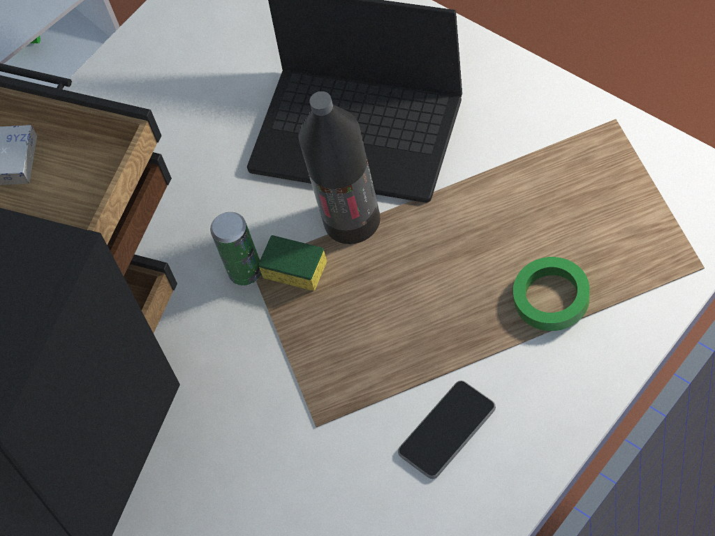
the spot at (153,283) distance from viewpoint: 233 cm
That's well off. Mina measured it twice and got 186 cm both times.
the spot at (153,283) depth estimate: 186 cm
